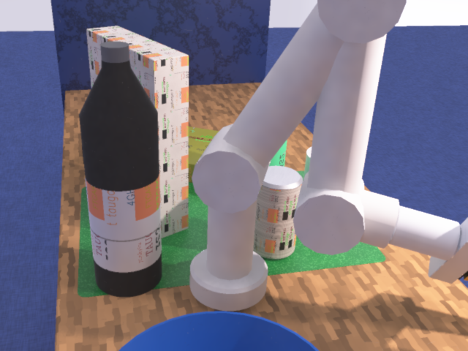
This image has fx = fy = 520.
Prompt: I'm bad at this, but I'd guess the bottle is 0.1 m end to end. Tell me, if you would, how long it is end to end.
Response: approx. 0.316 m

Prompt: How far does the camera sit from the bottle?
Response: approx. 0.583 m

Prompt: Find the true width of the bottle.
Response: approx. 0.084 m

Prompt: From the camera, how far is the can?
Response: approx. 0.705 m

